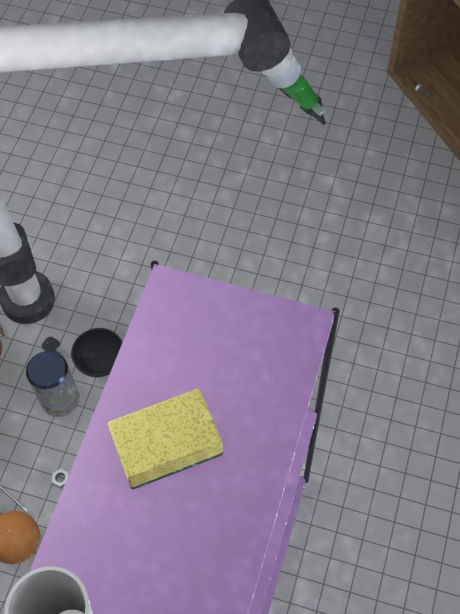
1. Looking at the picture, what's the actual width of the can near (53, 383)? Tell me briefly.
Around 0.06 m across.
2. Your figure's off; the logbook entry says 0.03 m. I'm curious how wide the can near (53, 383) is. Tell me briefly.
0.03 m
